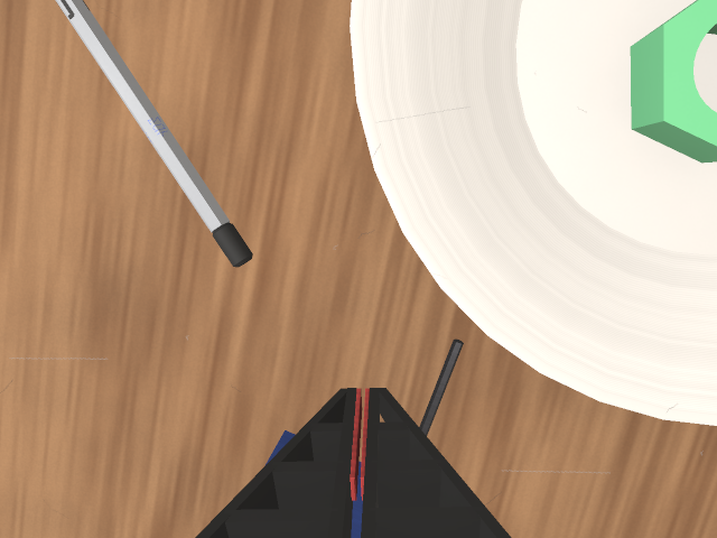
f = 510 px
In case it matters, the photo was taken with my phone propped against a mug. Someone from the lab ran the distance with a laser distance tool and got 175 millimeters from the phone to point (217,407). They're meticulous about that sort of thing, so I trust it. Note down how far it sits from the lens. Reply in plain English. 175 millimeters from the camera.
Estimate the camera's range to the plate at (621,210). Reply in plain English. It's 144 millimeters away.
